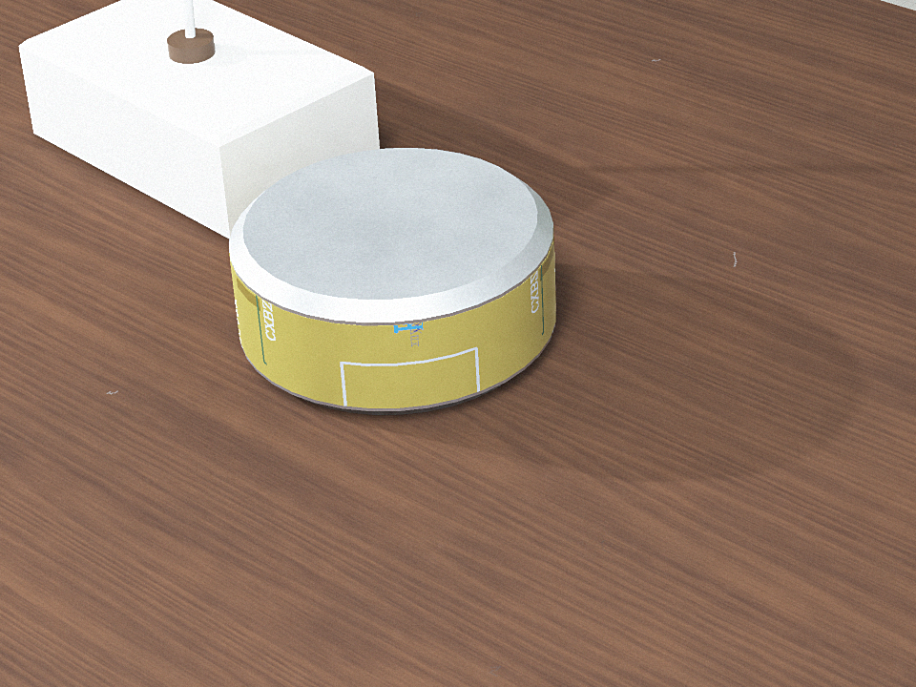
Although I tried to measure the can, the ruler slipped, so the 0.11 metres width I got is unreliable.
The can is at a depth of 0.569 metres.
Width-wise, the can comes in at 0.083 metres.
